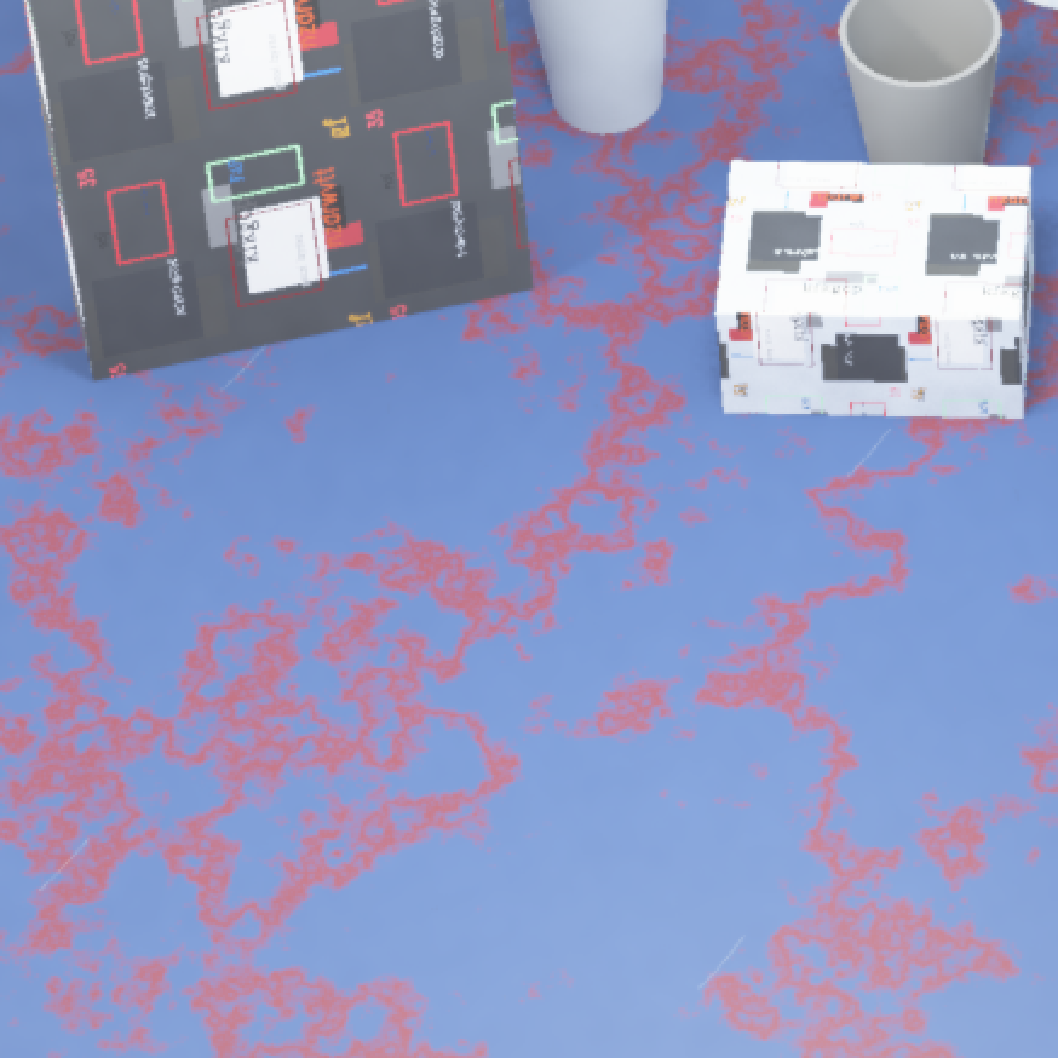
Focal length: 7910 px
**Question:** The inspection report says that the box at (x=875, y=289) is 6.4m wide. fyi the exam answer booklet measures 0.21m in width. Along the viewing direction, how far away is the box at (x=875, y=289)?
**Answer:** 3.39m

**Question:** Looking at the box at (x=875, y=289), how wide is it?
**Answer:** Roughly 0.13m. The 6.4m figure must have the wrong number or unit.

